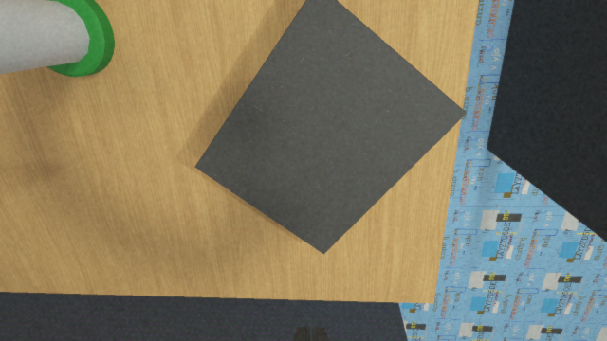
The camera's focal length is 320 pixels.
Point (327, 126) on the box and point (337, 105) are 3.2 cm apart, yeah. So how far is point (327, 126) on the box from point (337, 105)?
3.2 cm
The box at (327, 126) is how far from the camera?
about 45.4 cm
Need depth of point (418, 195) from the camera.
about 55 cm
